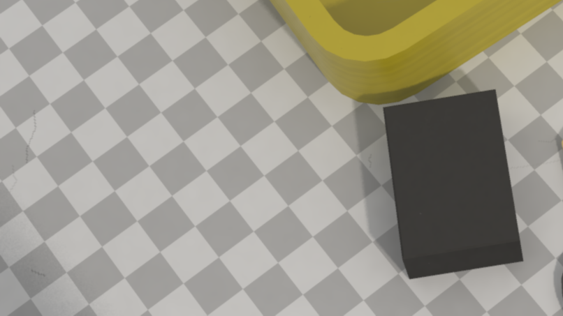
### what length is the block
Around 4.4 centimeters long.

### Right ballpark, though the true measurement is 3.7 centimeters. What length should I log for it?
You said it's 3.7 centimeters.

